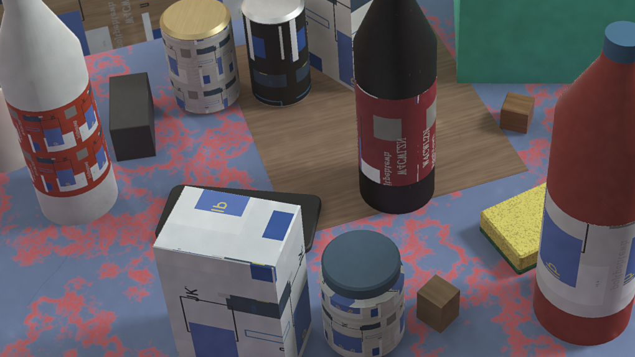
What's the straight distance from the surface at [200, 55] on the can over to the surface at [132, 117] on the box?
roughly 9.4 centimetres
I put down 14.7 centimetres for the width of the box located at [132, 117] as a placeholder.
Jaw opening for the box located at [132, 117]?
roughly 4.5 centimetres
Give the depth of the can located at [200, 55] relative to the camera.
roughly 111.4 centimetres
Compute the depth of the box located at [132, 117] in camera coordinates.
roughly 110.3 centimetres
